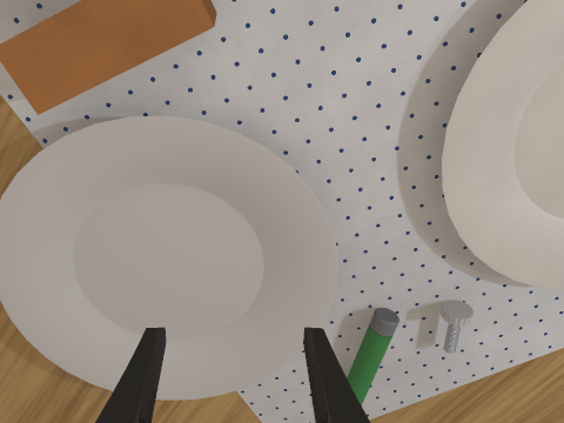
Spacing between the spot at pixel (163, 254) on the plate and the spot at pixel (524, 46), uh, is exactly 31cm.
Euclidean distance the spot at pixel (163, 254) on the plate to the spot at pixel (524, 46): 31cm.
